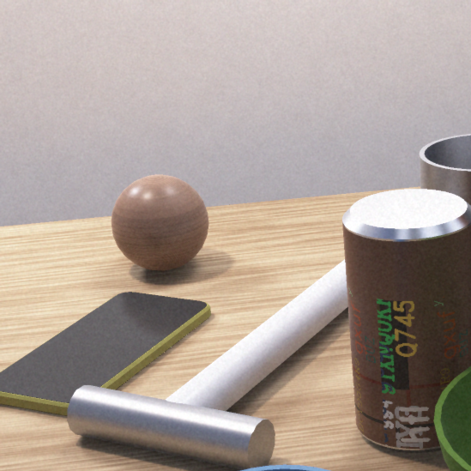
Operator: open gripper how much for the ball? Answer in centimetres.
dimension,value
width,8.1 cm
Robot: 8.1
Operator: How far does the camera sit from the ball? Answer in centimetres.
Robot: 106.7
